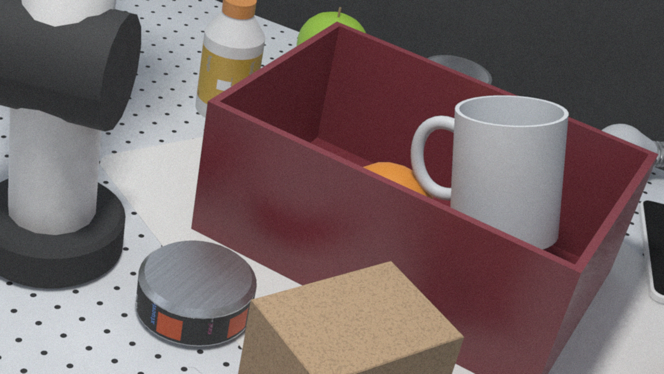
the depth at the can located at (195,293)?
75.9 cm.
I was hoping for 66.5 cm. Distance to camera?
75.9 cm.
